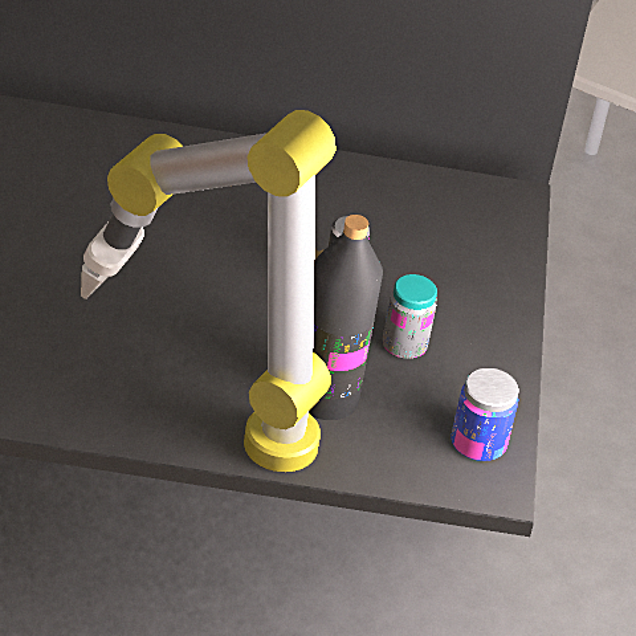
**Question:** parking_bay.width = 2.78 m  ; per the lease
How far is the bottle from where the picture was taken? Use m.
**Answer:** 3.13 m

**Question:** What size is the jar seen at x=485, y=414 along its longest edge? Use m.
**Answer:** 0.12 m

